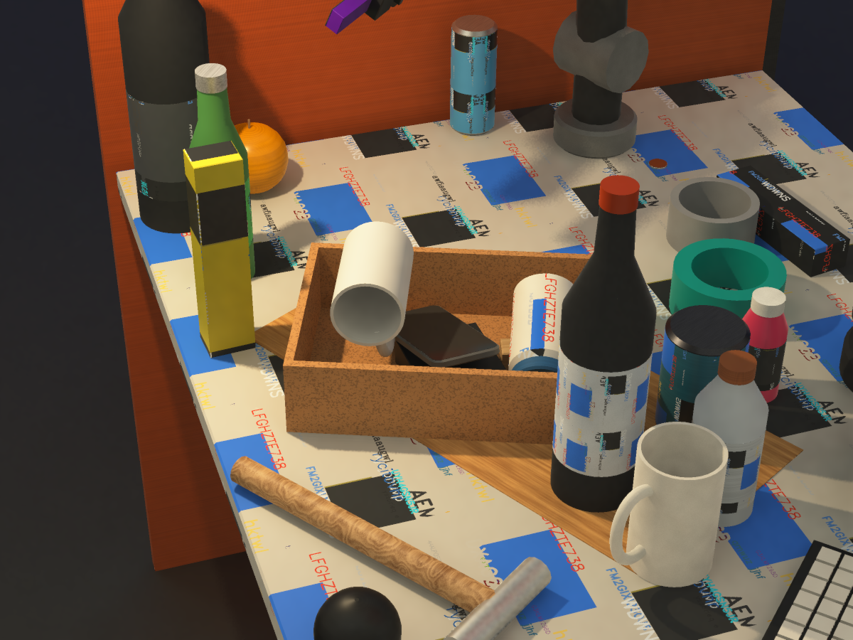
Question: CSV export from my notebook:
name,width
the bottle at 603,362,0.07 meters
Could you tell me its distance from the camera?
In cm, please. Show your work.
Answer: Real size = 7.0 cm, as given
Edges: (560, 339), (652, 348)
Size in the image = √((652 - 560)² + (348 - 339)²) = 92 px
Focal length ≈ 1630 px
Distance = focal length · real size / size in the image = 1630 · 7.0 / 92 = 124.0 cm
